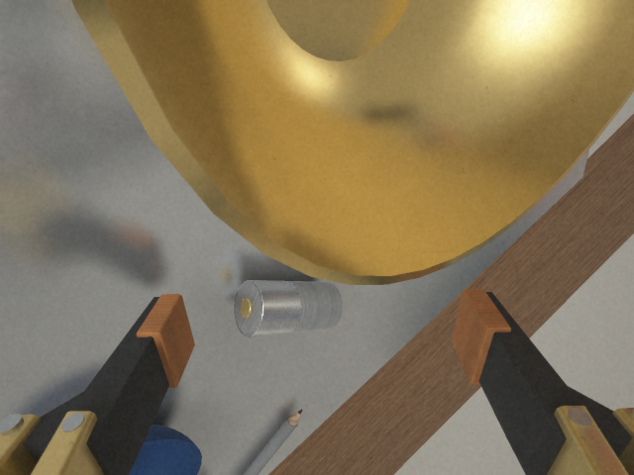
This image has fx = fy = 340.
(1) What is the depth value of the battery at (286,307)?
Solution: roughly 0.156 m
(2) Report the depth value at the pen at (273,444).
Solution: roughly 0.26 m
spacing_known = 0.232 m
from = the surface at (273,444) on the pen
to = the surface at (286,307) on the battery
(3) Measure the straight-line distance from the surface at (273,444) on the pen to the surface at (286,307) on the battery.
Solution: 0.232 m
